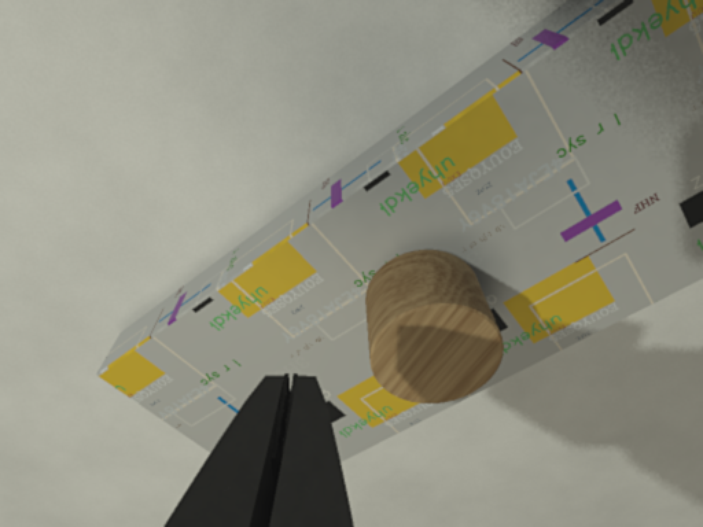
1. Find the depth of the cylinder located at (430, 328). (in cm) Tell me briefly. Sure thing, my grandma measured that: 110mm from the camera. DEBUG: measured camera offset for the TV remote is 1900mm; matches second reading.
According to the information above, 11 centimetres.
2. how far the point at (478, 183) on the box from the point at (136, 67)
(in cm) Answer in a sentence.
It comes to 8.9 centimetres.
